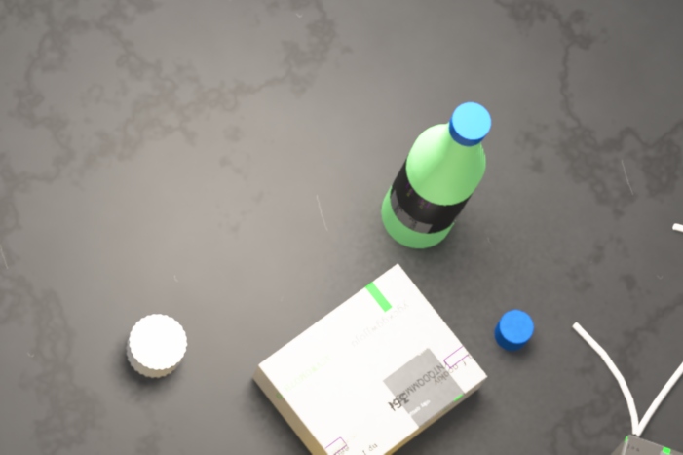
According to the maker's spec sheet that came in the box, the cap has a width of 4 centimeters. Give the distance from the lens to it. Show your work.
Actual size ~ 4.0 cm (given)
Edge pixels: (130, 333), (180, 358)
Size in the image = sqrt((180 - 130)**2 + (358 - 333)**2) = 56 px
Focal length ~ 3800 px
Depth = focal length * actual size / size in the image = 3800 * 4.0 / 56 = 271.4 cm
